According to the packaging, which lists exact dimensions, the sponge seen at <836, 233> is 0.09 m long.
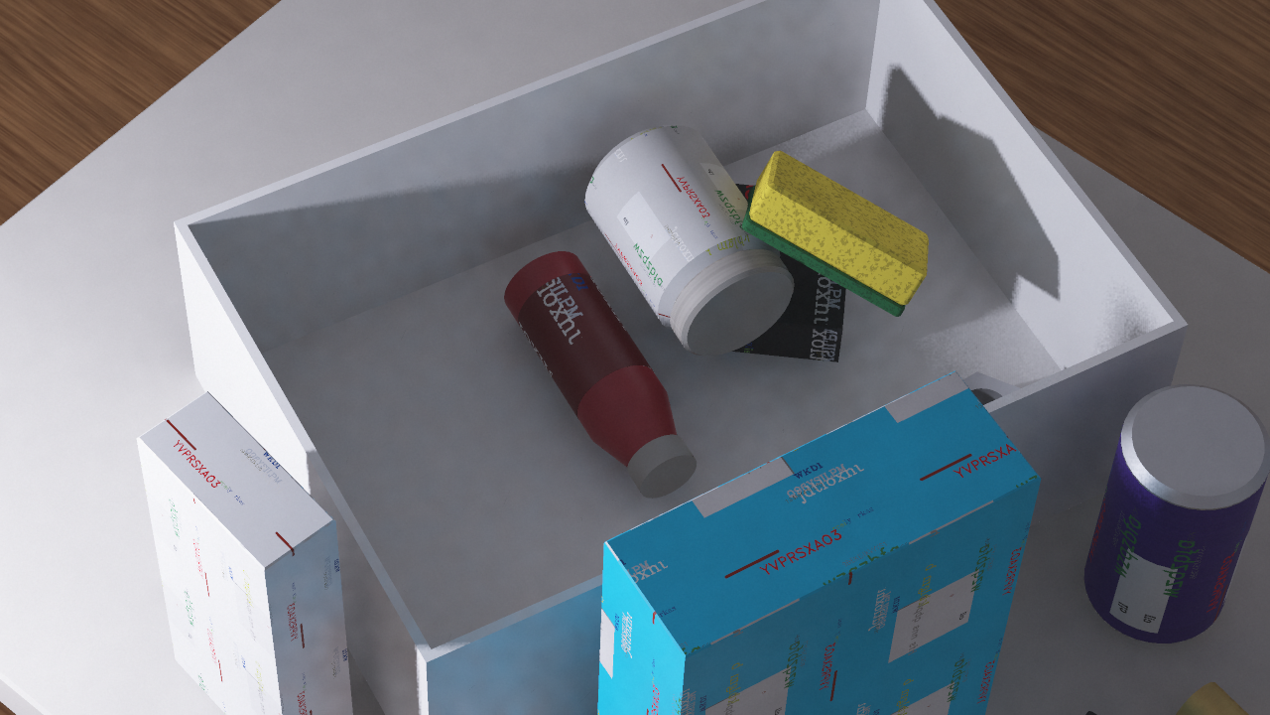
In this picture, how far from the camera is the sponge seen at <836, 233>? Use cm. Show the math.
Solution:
Real size = 9.0 cm (from the question)
Opposite edges: (754, 185), (921, 281)
Size in pixels = sqrt((921 - 754)**2 + (281 - 185)**2) = 193 px
Focal length ~ 3170 px
Depth = focal length * real size / size in pixels = 3170 * 9.0 / 193 = 147.8 cm
